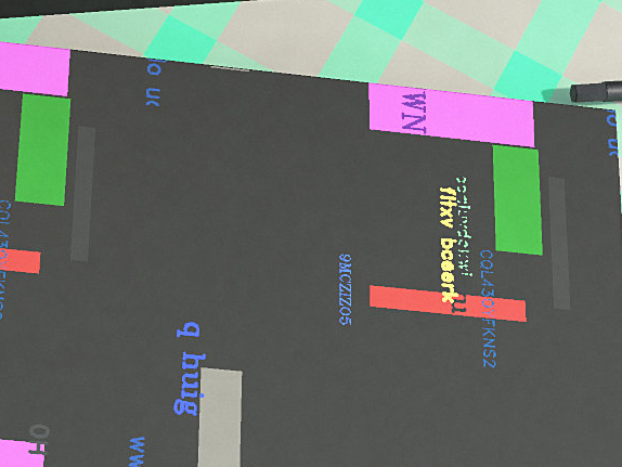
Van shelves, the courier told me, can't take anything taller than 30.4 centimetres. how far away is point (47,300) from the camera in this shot 63.1 centimetres, roughly.
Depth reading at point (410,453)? Somewhere near 63.4 centimetres.
